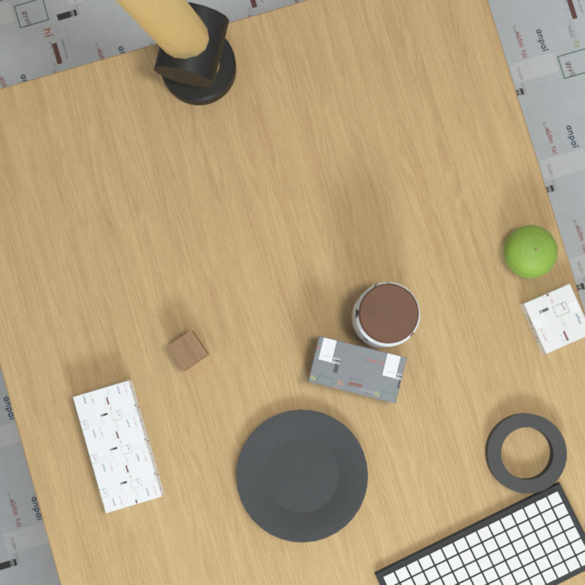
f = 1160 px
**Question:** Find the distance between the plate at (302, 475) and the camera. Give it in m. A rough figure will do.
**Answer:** 1.7

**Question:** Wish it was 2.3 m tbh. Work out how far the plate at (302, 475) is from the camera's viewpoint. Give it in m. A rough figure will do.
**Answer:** 1.7

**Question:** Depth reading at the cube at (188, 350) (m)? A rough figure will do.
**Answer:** 1.7

